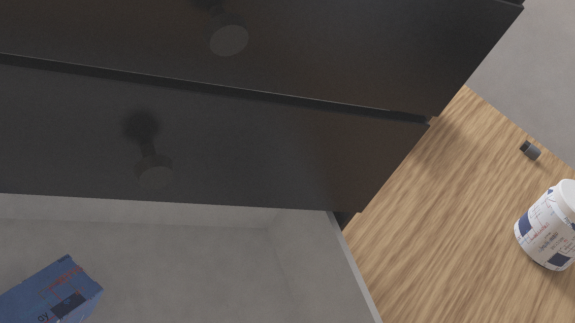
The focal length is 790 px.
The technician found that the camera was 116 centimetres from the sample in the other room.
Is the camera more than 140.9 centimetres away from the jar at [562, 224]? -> no
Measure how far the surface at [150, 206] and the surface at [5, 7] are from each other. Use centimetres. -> 32.8 centimetres
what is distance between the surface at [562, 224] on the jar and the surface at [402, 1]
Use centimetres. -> 56 centimetres
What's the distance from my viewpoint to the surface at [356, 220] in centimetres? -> 91.6 centimetres
